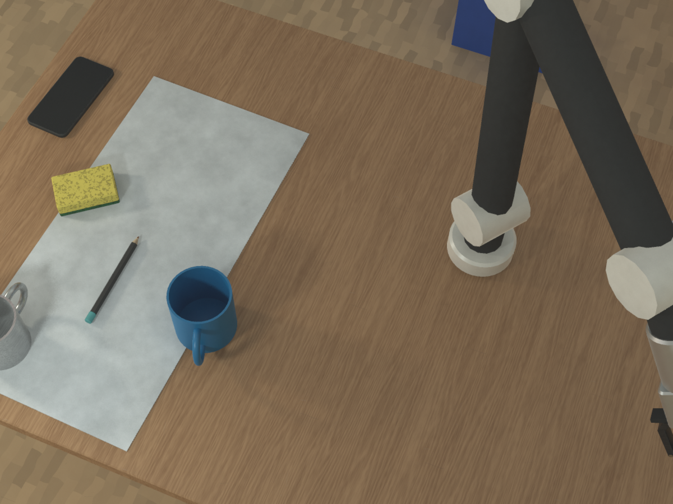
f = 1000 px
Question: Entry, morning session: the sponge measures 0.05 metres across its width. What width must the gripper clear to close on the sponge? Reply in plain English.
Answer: 0.05 metres wide.

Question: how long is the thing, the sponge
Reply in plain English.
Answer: 0.07 metres end to end.

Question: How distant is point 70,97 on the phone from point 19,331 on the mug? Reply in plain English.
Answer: It comes to 0.35 metres.

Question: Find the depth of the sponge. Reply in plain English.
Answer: 1.18 metres from the camera.

